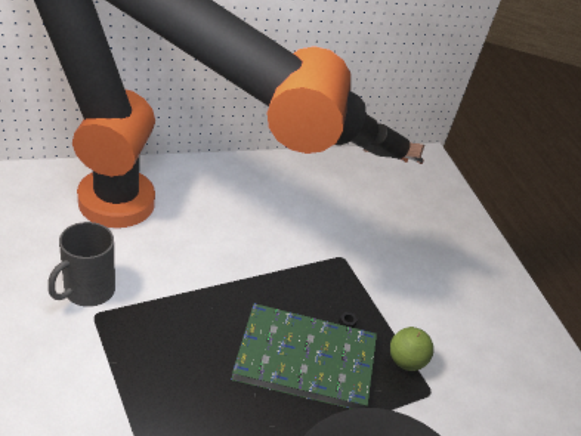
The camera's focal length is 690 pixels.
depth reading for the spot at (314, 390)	992 millimetres.
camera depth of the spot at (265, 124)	1385 millimetres.
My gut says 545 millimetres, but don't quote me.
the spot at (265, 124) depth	1385 millimetres.
